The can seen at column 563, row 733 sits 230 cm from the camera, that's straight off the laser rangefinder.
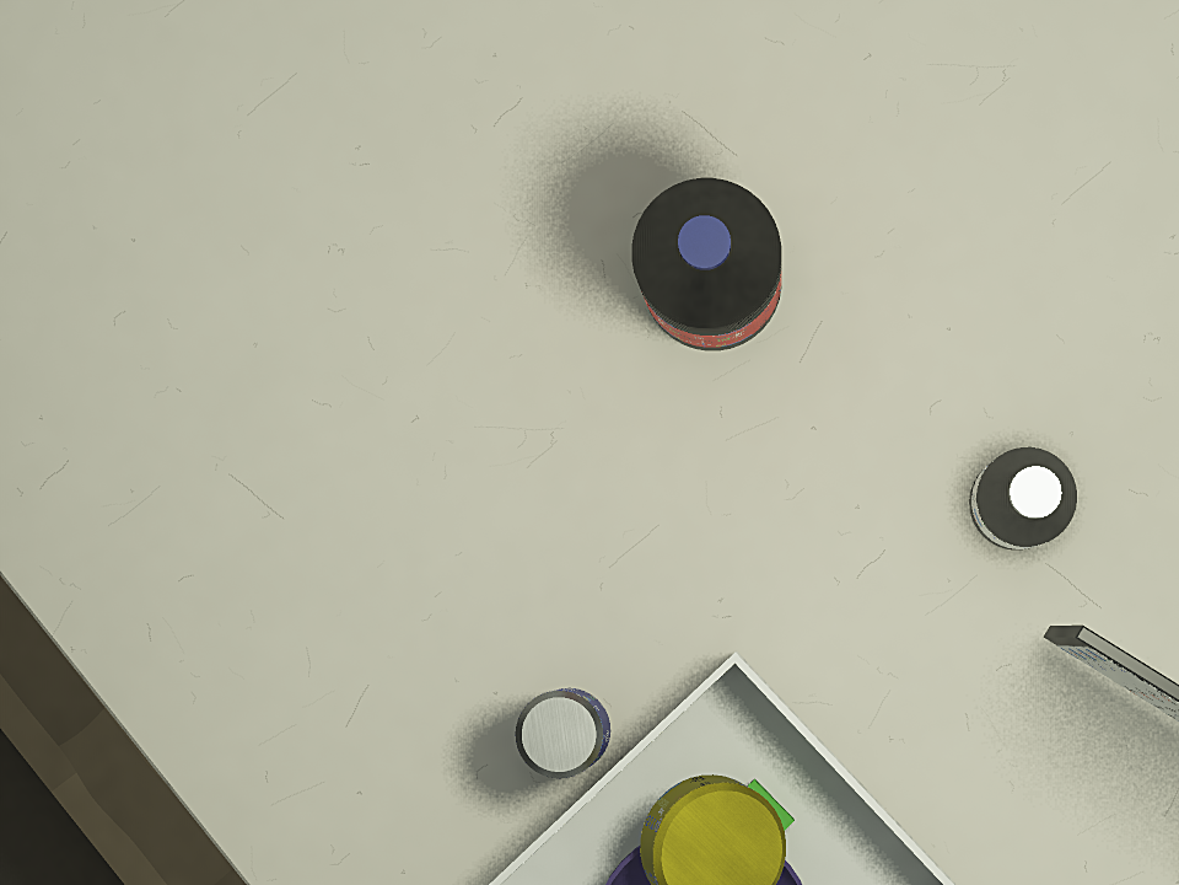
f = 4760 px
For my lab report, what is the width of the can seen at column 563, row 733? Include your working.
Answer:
Distance ~ 230.0 cm, as given
Edge pixels: (516, 733), (609, 733)
Size in pixels = 609 - 516 = 93 px
Actual size = distance * size in pixels / focal length = 230.0 * 93 / 4760 = 4.5 cm
